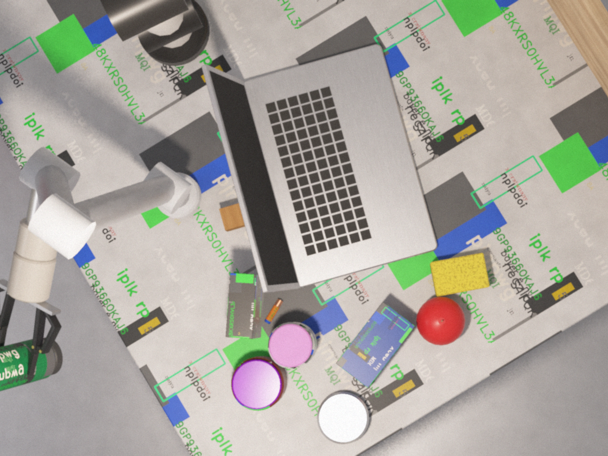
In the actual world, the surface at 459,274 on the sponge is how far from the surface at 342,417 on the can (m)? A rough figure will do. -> 0.3 m.
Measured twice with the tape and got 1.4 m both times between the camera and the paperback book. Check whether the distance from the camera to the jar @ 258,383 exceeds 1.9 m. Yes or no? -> Yes.
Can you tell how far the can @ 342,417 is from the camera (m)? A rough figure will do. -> 2.3 m.
